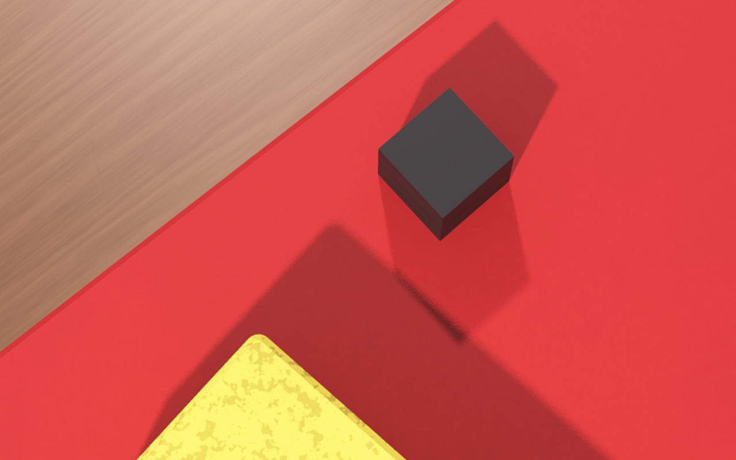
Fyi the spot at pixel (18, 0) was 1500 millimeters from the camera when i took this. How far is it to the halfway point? 750 millimeters
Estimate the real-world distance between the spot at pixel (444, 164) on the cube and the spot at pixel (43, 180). about 813 millimeters
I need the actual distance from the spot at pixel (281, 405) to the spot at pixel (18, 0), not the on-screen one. about 878 millimeters
